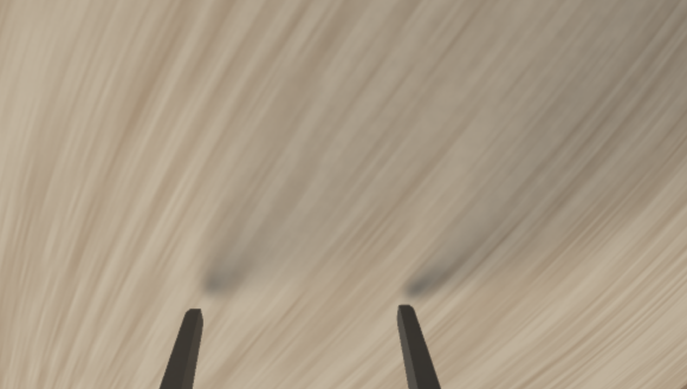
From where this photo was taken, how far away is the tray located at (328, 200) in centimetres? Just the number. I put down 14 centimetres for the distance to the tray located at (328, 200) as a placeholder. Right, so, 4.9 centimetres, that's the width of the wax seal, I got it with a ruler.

9.1

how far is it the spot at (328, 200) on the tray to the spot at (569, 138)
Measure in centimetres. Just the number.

4.5

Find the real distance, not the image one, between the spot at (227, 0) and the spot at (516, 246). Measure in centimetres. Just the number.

7

